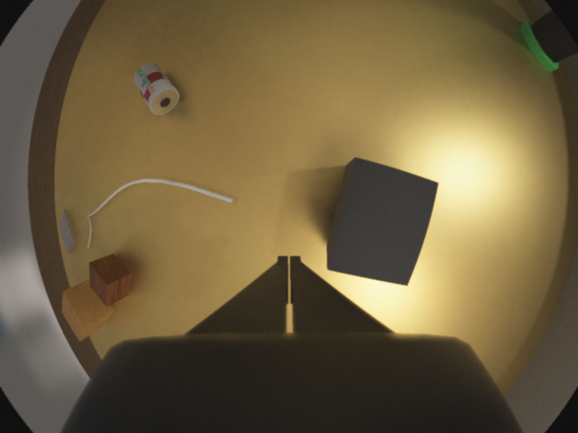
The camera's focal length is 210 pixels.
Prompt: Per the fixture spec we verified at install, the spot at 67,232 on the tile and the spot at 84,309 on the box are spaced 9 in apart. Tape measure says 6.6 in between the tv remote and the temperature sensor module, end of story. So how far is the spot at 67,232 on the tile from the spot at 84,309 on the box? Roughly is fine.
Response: 9 in.

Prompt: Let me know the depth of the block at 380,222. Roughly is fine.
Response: 6 in.

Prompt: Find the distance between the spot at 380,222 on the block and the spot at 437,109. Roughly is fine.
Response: 7 in.

